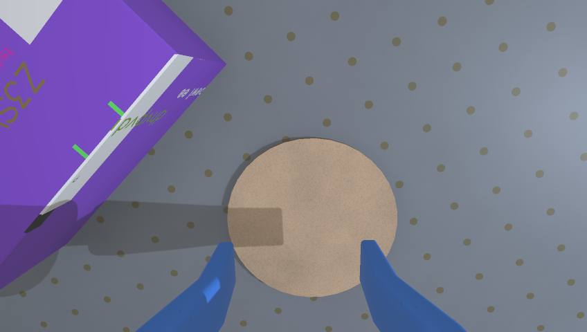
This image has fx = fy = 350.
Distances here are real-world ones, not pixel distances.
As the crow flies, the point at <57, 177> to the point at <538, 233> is 10 in.
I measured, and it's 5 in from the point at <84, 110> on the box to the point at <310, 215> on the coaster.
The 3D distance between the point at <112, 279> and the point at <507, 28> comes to 11 in.
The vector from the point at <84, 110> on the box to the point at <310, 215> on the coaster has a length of 5 in.
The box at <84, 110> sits 5 in from the camera.
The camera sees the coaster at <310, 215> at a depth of 8 in.
